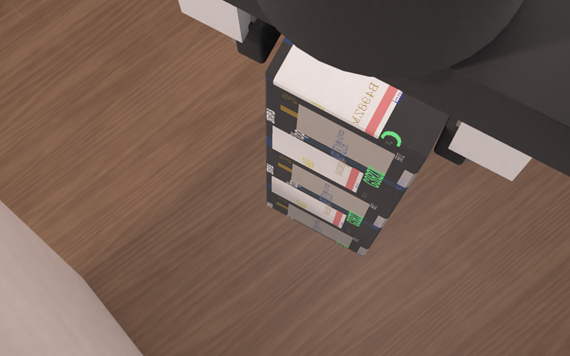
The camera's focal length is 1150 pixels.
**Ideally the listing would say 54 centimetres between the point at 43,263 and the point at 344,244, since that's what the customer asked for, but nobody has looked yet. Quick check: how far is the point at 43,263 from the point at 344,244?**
59.7 centimetres

